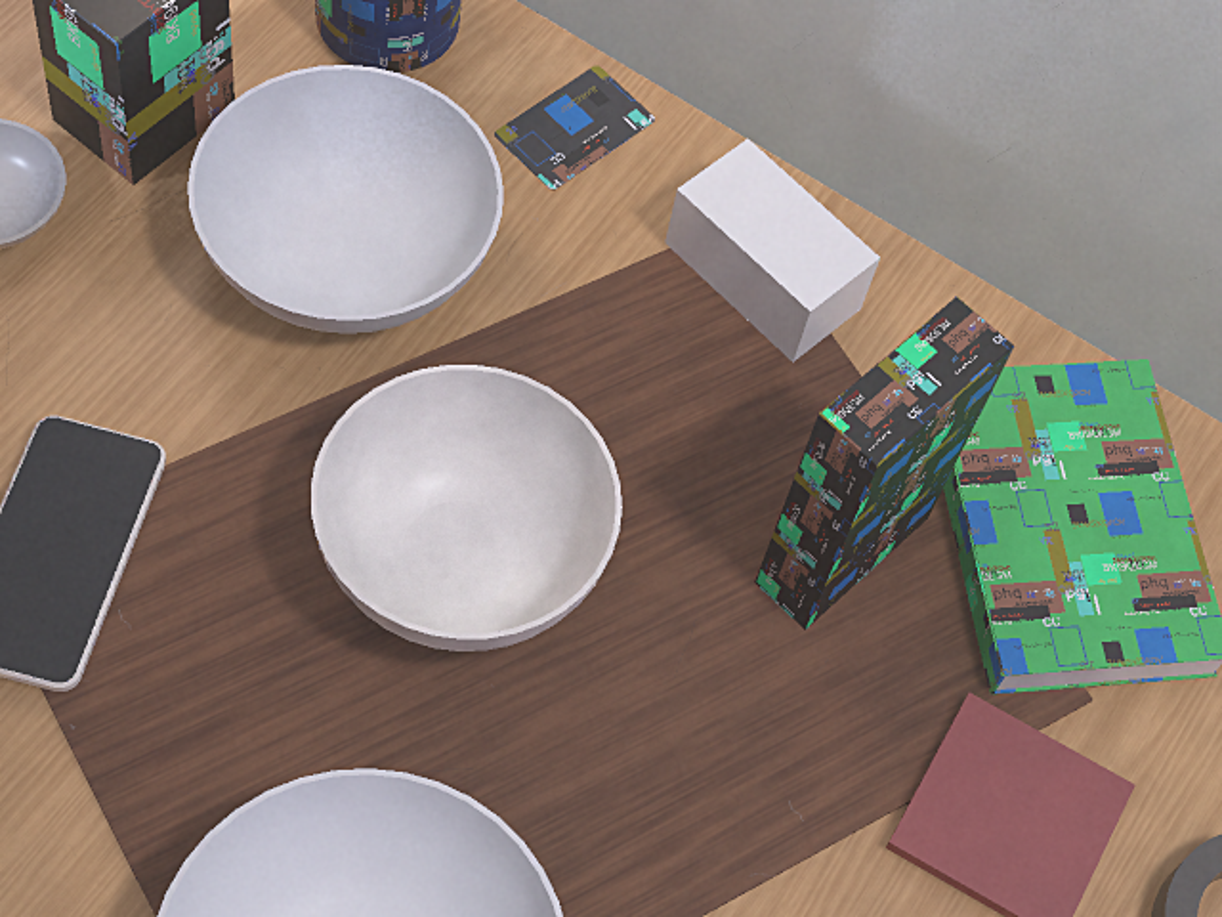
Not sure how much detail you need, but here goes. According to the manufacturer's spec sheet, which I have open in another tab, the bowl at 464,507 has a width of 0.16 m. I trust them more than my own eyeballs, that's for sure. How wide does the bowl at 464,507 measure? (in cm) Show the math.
Physical span ≈ 16.0 cm, as given
There's nothing to calculate: the width is 16.0 cm.
